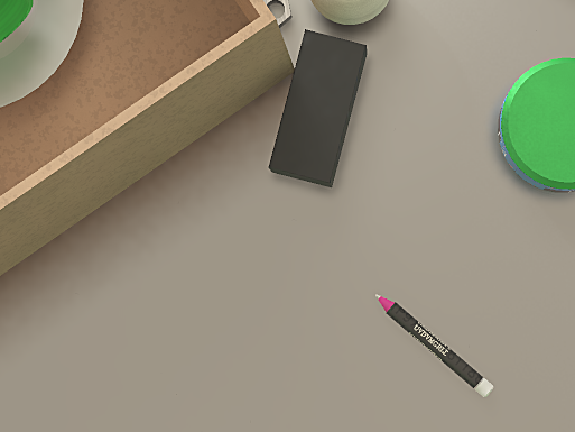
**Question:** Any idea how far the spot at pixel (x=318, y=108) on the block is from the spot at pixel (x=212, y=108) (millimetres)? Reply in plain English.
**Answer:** Approximately 71 mm.

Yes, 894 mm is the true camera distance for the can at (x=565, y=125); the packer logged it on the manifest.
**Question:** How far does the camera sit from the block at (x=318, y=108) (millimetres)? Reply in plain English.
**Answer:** It's 908 mm away.

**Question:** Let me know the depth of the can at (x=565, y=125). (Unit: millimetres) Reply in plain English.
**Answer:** According to the information above, 894 mm.

